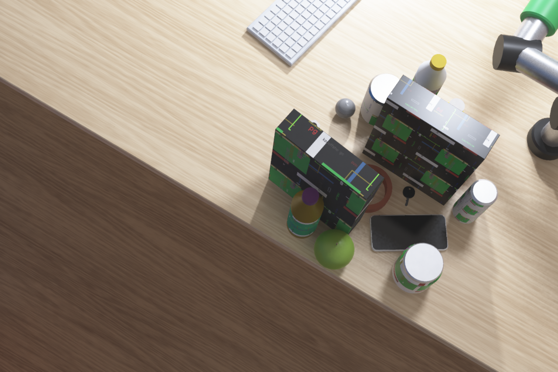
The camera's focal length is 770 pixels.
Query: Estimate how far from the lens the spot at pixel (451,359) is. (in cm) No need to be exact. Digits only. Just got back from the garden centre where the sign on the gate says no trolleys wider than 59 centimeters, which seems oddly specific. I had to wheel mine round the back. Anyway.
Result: 230
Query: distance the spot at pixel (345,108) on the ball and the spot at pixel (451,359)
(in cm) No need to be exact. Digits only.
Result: 105
